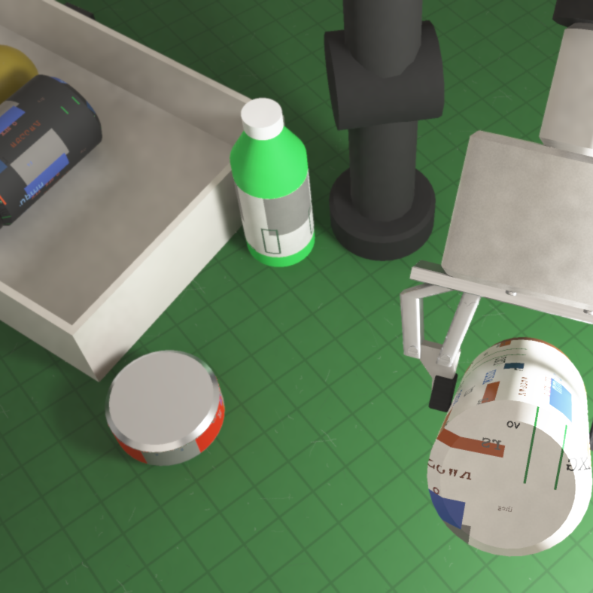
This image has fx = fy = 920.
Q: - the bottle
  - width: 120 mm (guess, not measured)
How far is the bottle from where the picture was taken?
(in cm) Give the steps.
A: Real size ≈ 5.7 cm
Edges: (235, 187), (308, 177)
Size in pixels = √((308 − 235)² + (187 − 177)²) = 74 px
Depth = focal length × real size / size in pixels = 920 × 5.7 / 74 = 70.9 cm
